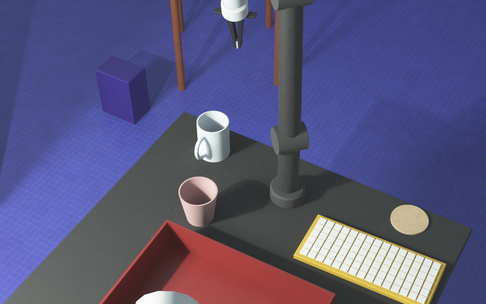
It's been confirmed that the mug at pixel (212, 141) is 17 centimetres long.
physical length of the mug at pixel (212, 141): 17 centimetres
